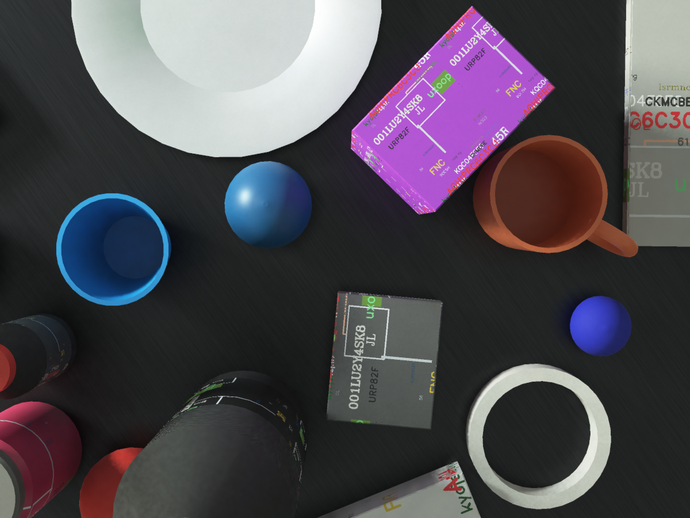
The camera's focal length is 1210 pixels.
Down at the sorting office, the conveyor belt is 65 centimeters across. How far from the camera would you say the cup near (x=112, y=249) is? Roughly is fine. About 82 centimeters.
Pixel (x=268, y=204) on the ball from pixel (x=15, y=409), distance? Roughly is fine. About 21 centimeters.
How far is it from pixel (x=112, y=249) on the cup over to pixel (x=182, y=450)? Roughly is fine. About 27 centimeters.
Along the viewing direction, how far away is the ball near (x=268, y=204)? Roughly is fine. About 76 centimeters.
